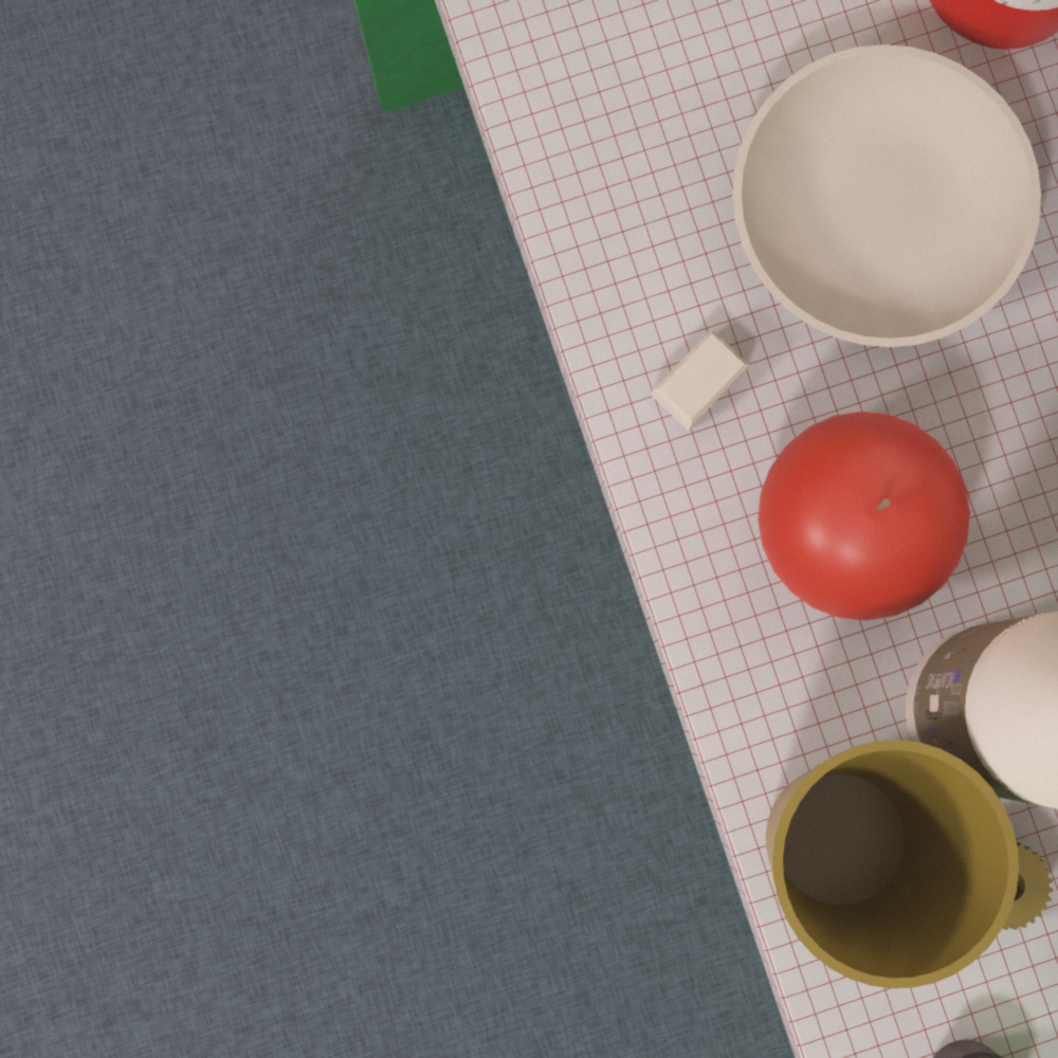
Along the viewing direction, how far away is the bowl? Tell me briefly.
About 690 mm from the camera.
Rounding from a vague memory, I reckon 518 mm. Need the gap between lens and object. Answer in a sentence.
It's 690 mm away.
